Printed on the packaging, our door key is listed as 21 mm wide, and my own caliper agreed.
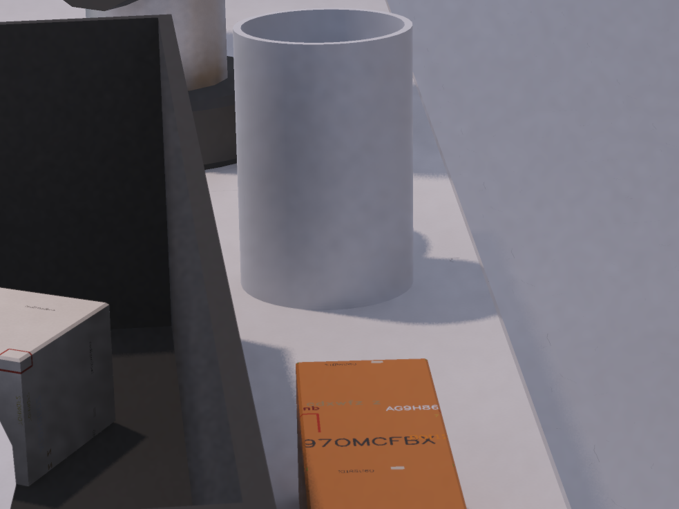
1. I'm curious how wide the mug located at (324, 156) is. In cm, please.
6.8 cm
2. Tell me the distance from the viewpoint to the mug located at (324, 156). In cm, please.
70 cm
